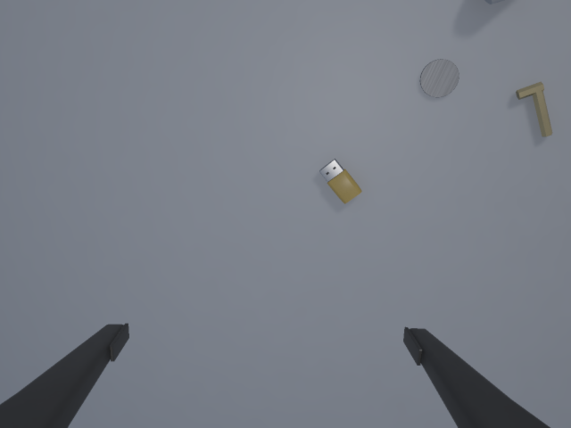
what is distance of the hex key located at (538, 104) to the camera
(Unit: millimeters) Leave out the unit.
291

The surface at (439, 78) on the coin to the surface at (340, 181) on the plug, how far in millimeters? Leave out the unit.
100

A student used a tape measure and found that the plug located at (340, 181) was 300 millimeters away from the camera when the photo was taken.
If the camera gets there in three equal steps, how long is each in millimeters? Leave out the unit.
100

